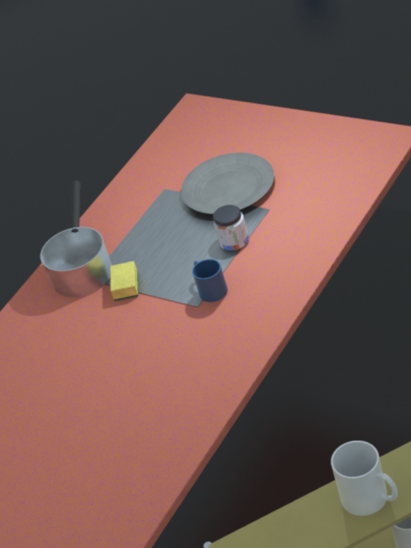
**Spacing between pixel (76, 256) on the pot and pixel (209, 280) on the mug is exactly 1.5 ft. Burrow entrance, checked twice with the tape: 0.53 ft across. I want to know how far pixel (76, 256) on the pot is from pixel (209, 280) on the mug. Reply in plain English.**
It's 1.5 ft.

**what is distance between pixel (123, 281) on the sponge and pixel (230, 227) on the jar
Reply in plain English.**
1 ft

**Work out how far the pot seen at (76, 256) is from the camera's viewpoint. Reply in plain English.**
It's 11.8 ft away.

